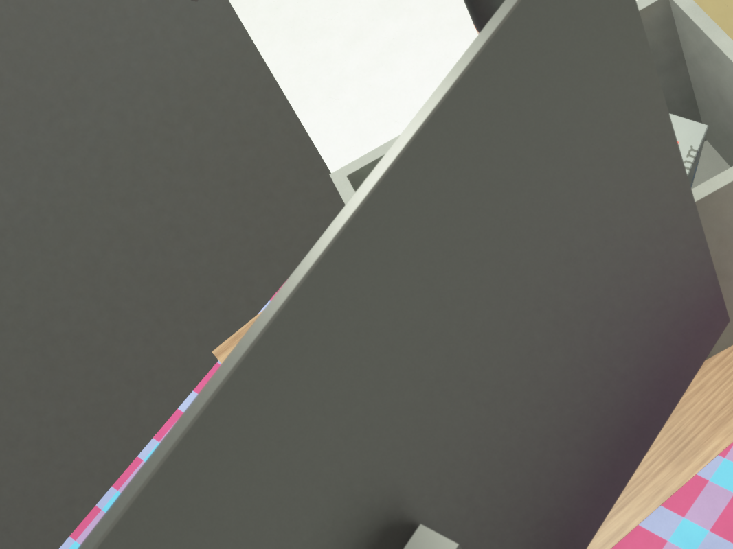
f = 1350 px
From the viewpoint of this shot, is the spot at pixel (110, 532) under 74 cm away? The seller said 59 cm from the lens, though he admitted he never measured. yes
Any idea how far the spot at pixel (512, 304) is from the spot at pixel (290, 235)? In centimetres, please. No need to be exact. Approximately 99 cm.
